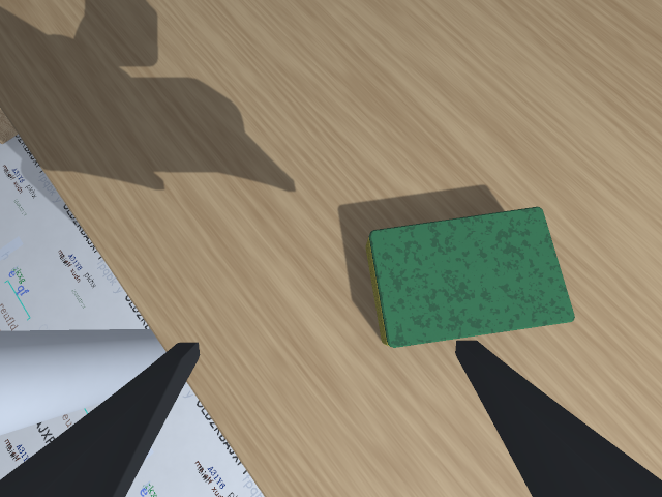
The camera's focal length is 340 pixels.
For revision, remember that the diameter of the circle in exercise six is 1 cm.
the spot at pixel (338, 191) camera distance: 26 cm
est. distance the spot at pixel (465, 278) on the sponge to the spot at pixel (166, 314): 21 cm
